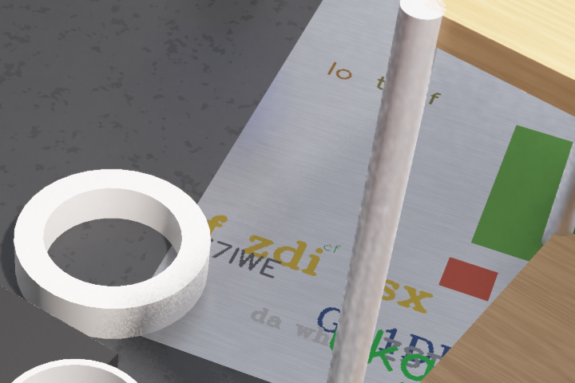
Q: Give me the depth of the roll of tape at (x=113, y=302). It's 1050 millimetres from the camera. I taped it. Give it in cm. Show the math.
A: Distance ≈ 105.0 cm (from the question)
So the depth is 105.0 cm.
